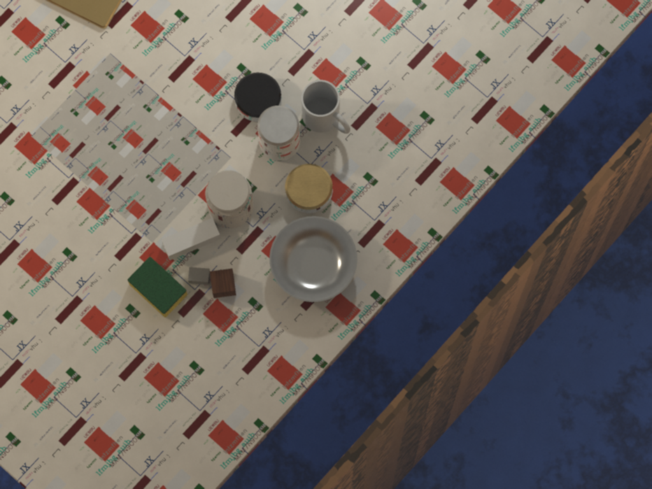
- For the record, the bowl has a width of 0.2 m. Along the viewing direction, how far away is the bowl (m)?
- 5.39 m
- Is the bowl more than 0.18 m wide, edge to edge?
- yes
